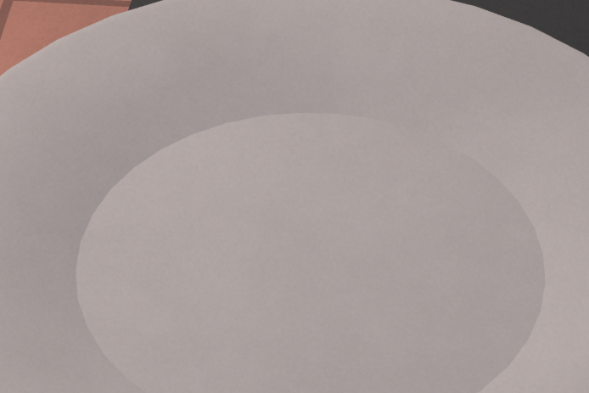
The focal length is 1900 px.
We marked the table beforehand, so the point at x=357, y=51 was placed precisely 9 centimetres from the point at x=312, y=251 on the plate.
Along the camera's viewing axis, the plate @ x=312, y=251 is 57.3 centimetres out.
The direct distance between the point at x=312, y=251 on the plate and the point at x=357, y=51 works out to 9 centimetres.
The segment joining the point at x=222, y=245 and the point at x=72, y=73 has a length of 8.6 centimetres.
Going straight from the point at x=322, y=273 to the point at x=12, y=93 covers 12 centimetres.
